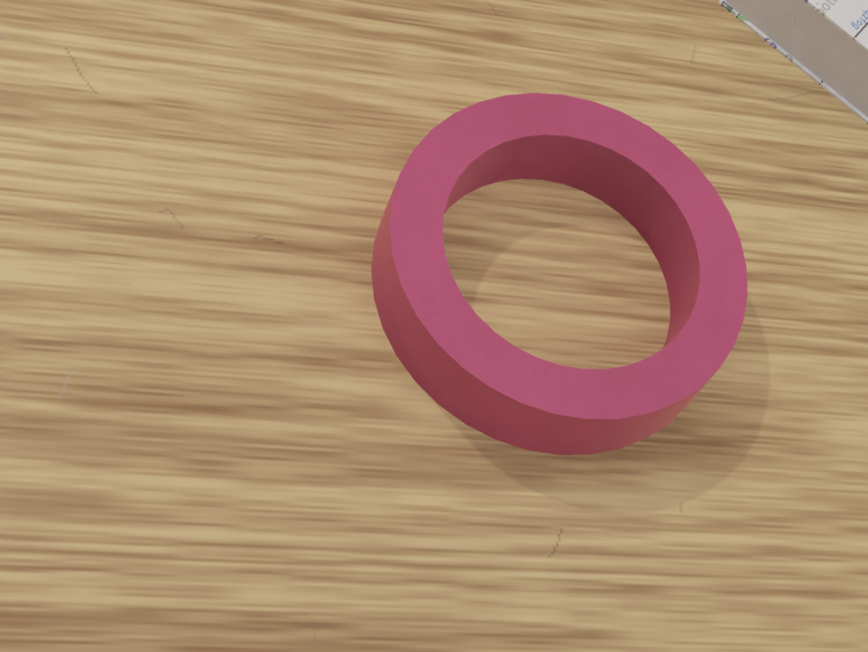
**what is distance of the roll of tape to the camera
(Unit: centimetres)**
43.2 cm.

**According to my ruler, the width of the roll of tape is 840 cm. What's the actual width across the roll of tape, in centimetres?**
It looks closer to 10.3 cm, so I'd double-check that 840 cm.

